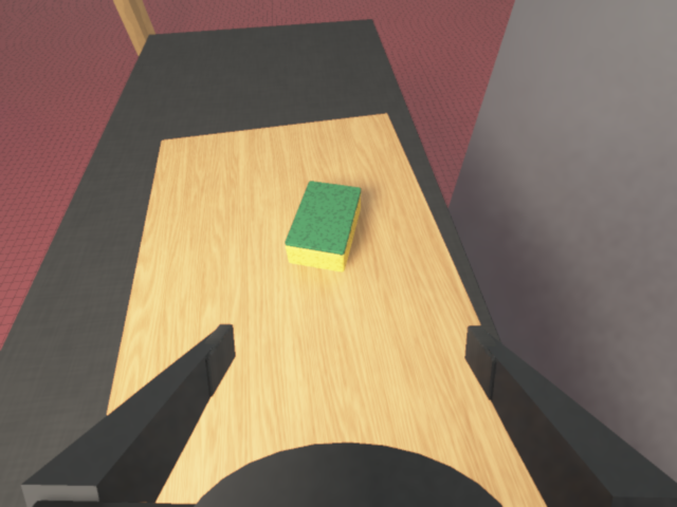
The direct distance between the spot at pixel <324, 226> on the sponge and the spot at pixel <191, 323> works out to 179 millimeters.
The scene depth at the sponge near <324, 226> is 410 millimeters.
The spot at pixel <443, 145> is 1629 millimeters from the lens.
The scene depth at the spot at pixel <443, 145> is 1629 millimeters.
